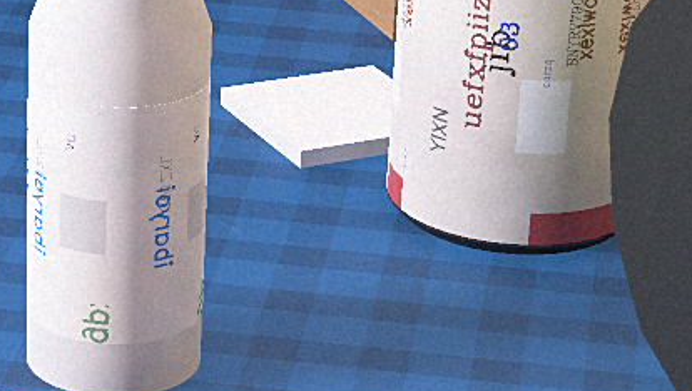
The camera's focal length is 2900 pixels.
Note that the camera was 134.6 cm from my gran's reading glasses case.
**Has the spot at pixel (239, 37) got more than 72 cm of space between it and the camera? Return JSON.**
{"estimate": true}

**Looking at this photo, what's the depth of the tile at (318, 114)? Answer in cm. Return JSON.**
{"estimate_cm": 89.6}

